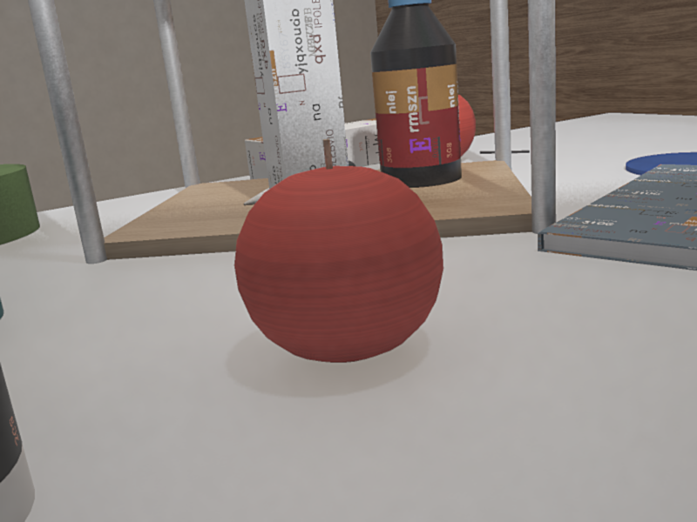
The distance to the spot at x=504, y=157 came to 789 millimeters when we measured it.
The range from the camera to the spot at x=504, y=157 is 789 millimeters.
